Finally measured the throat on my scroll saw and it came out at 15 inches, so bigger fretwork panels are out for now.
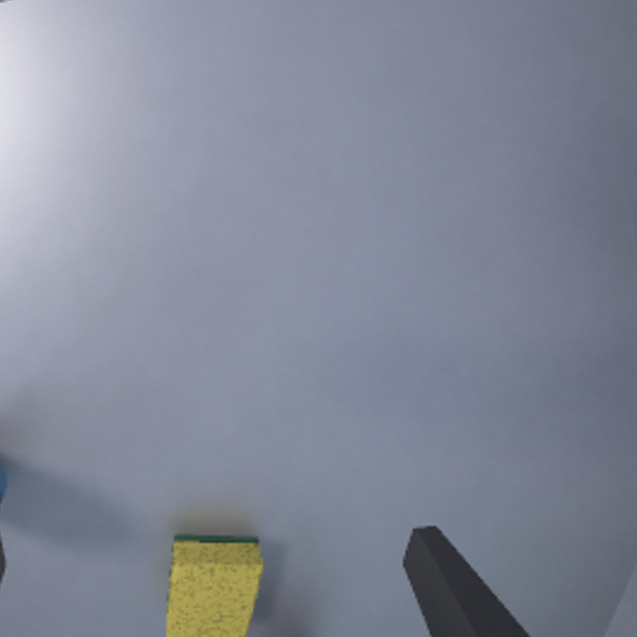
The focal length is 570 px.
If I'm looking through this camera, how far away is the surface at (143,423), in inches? 12.5
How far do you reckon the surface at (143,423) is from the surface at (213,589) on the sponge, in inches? 4.9
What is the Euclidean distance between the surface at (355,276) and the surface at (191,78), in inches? 5.4
